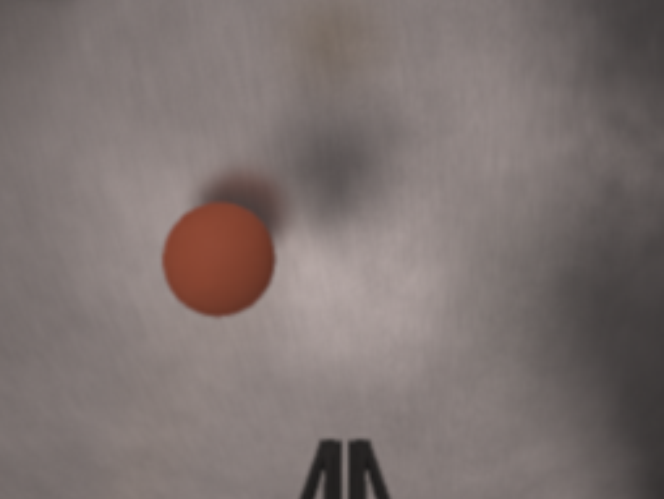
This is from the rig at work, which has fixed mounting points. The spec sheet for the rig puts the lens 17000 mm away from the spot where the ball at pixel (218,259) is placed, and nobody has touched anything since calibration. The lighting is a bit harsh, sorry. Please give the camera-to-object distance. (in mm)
I think there's been a mix-up: it looks like 126 mm, not 17000 mm.

